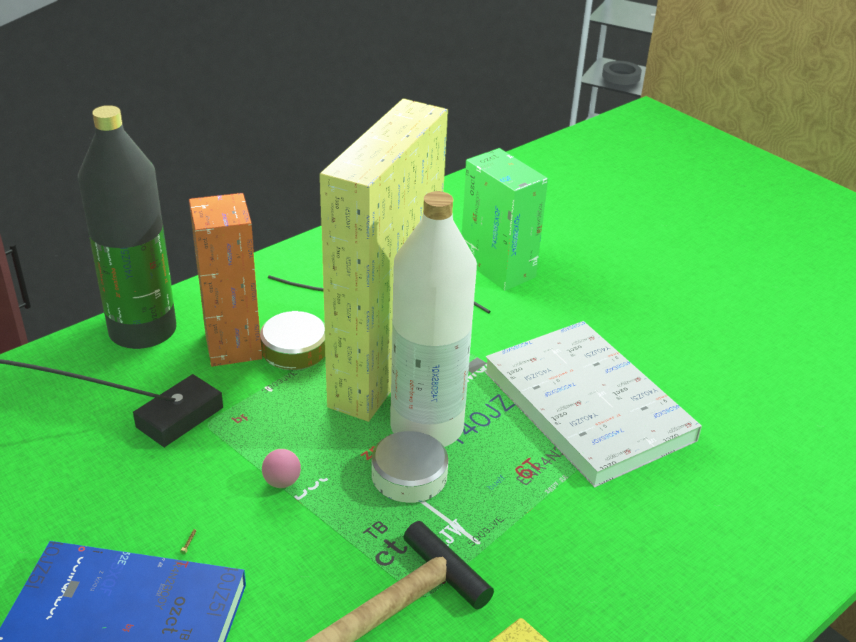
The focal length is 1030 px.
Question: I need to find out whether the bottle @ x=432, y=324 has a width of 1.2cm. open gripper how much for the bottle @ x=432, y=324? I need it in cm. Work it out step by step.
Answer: Depth: about 110.5 cm
Edges: (392, 316), (472, 320)
Size in the image = sqrt((472 - 392)^2 + (320 - 316)^2) = 80 px
True size = depth * size in the image / focal length = 110.5 * 80 / 1030 = 8.6 cm
